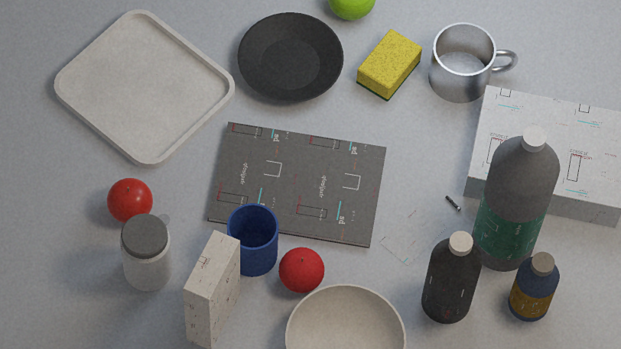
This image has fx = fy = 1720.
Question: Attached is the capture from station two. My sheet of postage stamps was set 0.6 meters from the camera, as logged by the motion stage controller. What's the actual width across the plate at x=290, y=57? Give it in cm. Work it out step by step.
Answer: Distance from the camera ≈ 253.3 cm
Opposite edges: (238, 57), (343, 57)
Span in pixels = 343 - 238 = 105 px
Physical span = distance from the camera × span in pixels / focal length = 253.3 × 105 / 1720 = 15.5 cm
